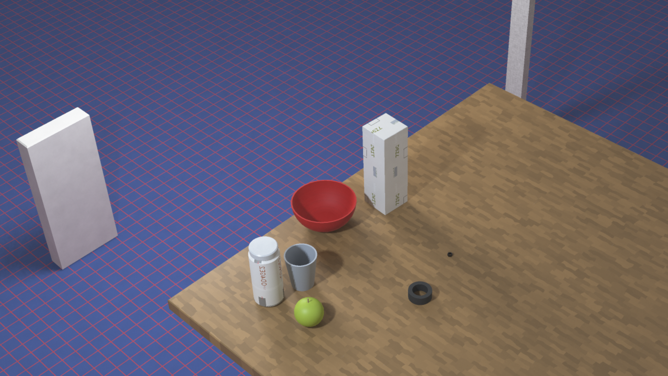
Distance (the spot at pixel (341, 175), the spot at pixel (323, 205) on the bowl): 5.1 feet
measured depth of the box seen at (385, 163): 7.4 feet
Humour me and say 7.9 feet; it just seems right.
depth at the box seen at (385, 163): 7.4 feet
